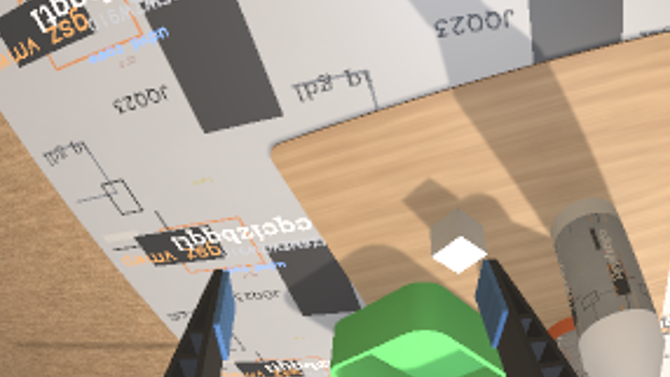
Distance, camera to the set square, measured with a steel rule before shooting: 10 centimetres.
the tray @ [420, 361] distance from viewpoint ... 48 centimetres
